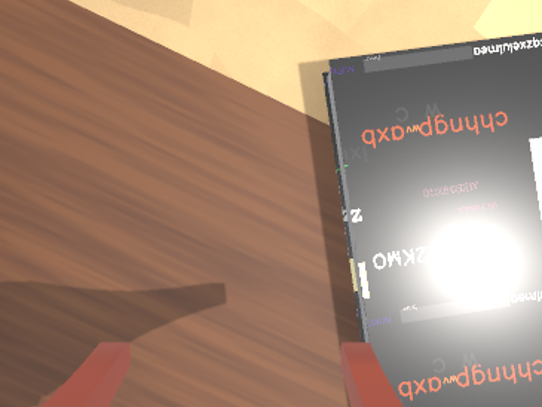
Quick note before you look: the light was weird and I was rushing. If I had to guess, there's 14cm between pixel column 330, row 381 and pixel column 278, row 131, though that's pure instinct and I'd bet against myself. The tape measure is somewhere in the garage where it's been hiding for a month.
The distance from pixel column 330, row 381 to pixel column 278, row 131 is 10cm.
